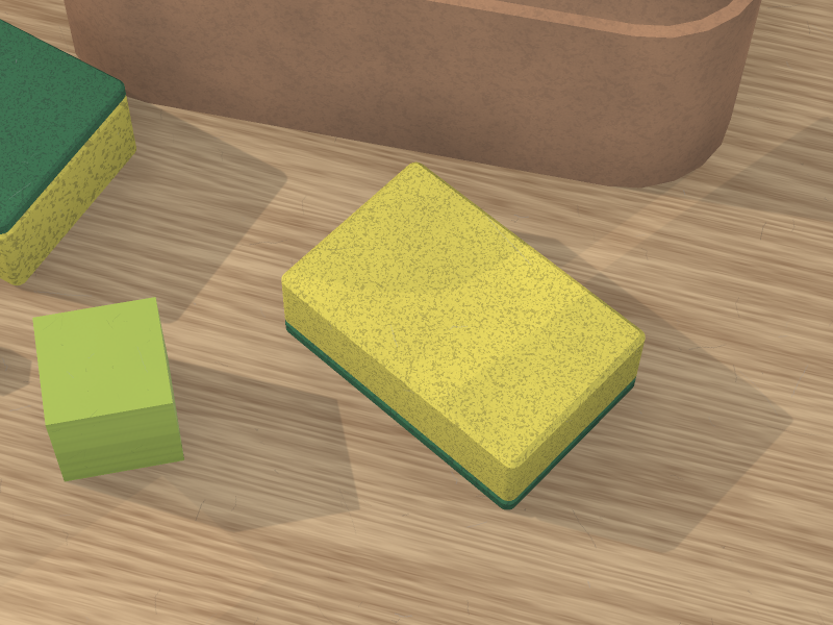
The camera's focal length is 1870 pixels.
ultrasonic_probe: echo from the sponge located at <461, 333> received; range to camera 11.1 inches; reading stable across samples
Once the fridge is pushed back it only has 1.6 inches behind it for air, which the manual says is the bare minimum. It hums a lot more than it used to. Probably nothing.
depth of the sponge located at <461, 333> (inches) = 11.1
